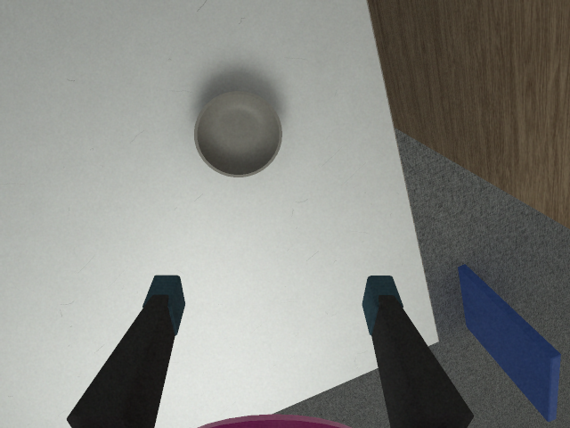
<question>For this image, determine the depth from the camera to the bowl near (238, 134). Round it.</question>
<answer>37cm</answer>
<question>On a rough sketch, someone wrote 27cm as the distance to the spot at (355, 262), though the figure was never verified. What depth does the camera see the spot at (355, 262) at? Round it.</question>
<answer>49cm</answer>
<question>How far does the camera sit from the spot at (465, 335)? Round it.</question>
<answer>218cm</answer>
